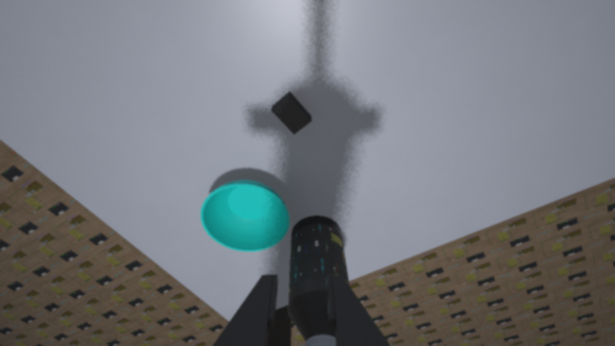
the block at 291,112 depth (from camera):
28.3 cm
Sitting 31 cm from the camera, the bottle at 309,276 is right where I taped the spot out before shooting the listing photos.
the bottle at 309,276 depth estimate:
31 cm
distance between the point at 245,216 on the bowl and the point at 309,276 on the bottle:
11.6 cm
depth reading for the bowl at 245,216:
38 cm
